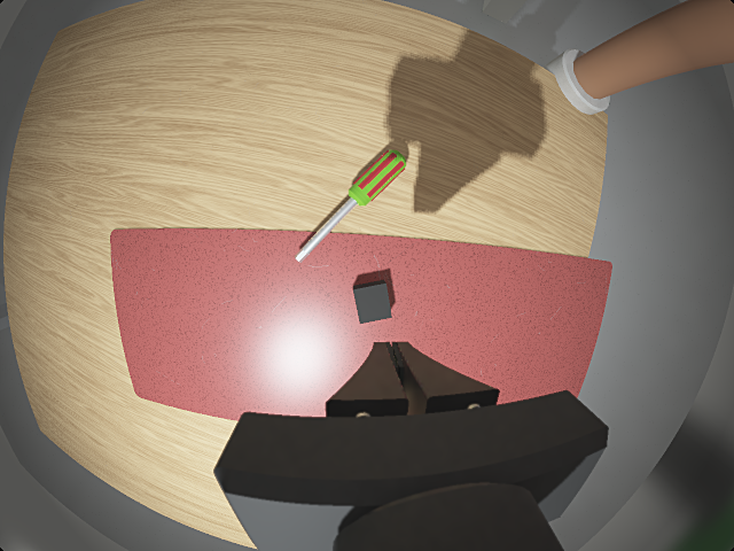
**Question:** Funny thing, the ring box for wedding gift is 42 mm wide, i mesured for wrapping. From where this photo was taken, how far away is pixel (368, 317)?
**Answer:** I'd say 252 mm.

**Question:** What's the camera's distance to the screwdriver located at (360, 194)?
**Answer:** The screwdriver located at (360, 194) sits about 227 mm away.

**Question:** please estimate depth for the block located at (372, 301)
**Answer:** Roughly 249 mm from the viewpoint.

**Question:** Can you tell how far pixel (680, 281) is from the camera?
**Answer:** 1139 mm, roughly.

